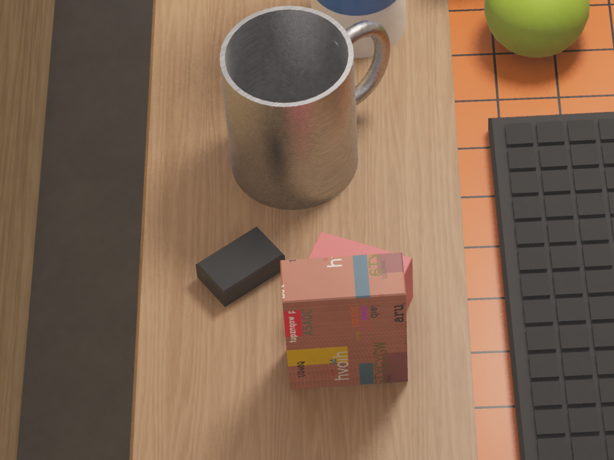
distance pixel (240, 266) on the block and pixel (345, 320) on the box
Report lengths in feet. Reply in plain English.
They're about 0.4 feet apart.

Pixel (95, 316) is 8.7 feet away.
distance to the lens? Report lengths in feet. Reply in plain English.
8.7 feet.

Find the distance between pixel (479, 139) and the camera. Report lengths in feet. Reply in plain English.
The camera is 5.2 feet from pixel (479, 139).

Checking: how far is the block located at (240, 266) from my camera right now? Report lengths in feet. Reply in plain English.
4.9 feet from the camera.

